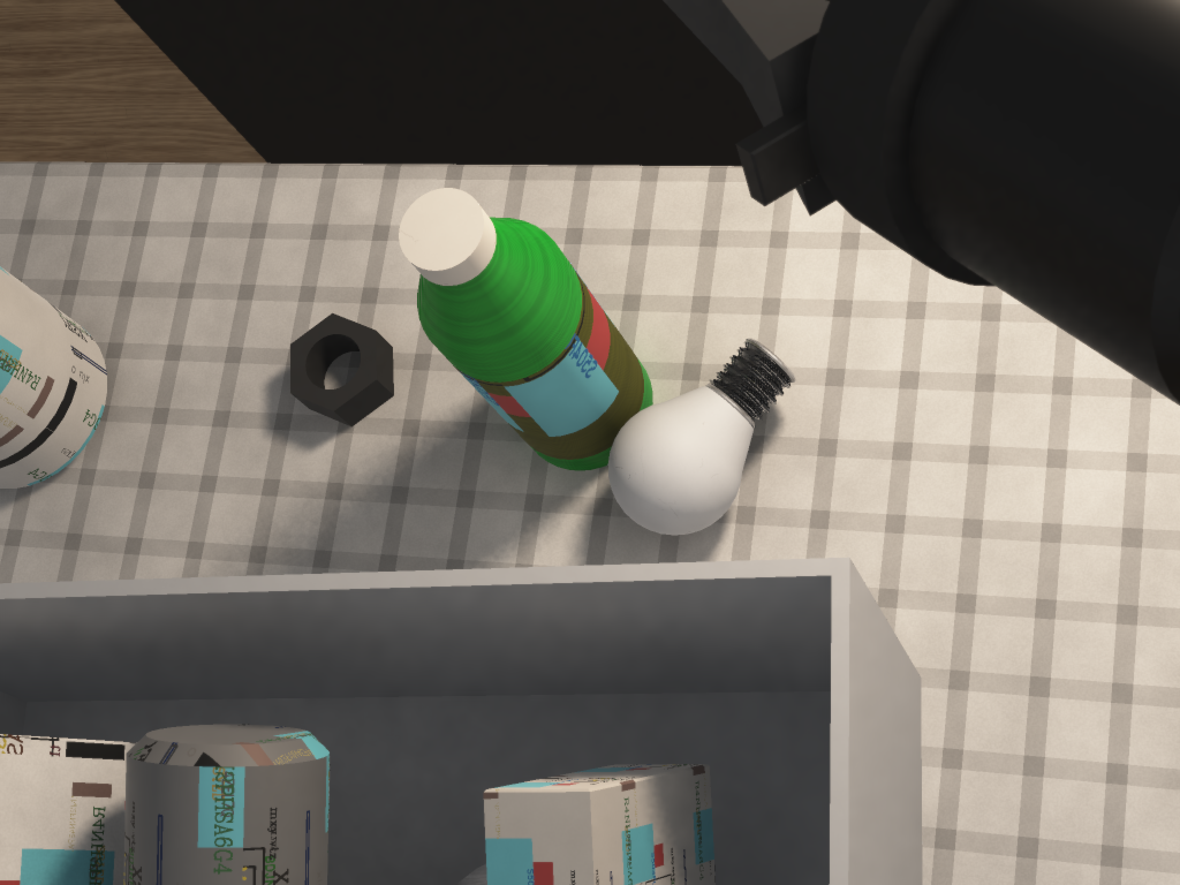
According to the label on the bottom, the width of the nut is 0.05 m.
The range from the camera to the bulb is 0.9 m.
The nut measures 0.05 m across.
